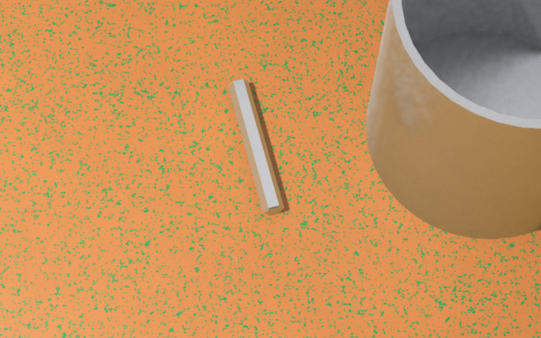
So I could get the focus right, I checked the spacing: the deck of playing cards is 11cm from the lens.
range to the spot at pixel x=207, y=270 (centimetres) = 48
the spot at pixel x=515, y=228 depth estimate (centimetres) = 48
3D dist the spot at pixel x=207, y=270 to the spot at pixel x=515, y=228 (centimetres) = 11
